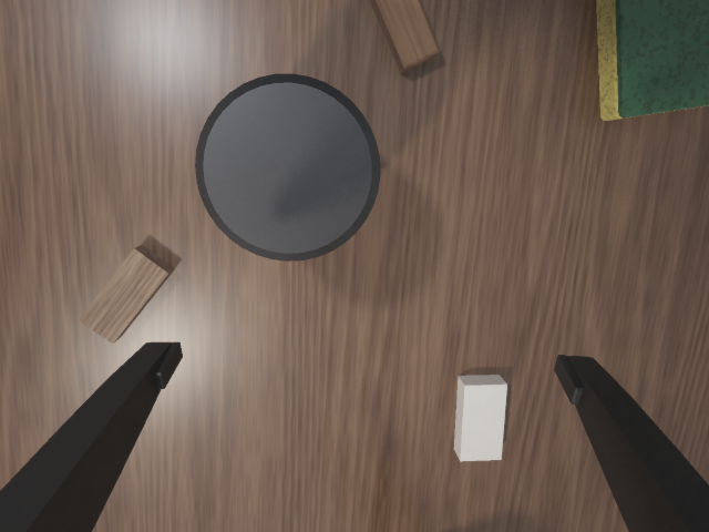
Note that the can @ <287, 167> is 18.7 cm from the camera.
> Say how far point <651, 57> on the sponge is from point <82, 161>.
It comes to 33.9 cm.
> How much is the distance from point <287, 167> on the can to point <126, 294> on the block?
I get 16.1 cm.
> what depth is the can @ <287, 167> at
18.7 cm.
